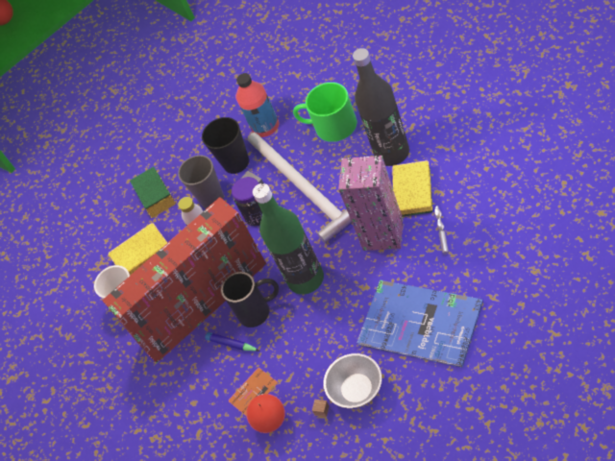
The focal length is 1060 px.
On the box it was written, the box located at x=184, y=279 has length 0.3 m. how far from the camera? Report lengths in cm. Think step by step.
True size ≈ 30.0 cm (your figure)
Edge pixels: (129, 331), (246, 228)
Size in the image = √((246 − 129)² + (331 − 228)²) = 156 px
Distance = focal length × true size / size in the image = 1060 × 30.0 / 156 = 203.8 cm
